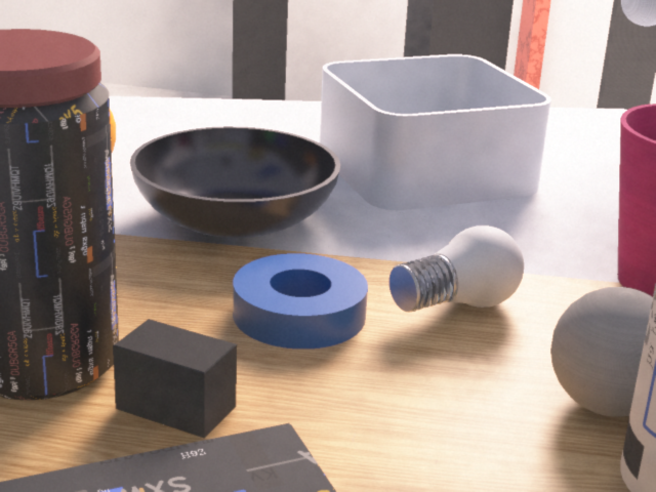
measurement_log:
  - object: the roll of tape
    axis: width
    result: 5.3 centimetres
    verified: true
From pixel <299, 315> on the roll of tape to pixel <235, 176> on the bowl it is 16.2 centimetres.
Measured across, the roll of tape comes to 5.3 centimetres.
